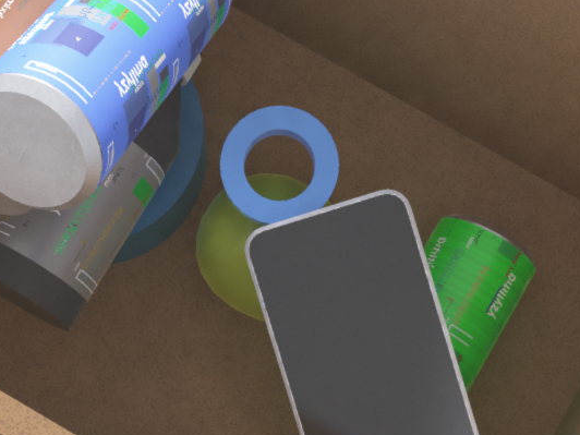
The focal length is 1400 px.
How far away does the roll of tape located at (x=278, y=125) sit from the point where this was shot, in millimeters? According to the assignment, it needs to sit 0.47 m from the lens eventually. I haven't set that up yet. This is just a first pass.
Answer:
621 millimeters.
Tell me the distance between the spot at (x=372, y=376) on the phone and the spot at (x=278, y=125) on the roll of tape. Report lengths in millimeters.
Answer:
I get 119 millimeters.
